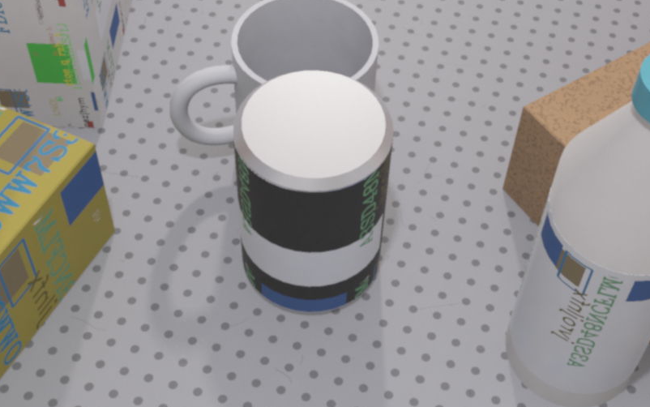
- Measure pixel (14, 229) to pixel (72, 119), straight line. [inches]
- 5.7 inches.
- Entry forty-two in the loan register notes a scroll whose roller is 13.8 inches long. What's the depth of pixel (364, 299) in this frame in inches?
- 21.2 inches.
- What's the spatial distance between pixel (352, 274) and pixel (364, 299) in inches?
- 1.3 inches.
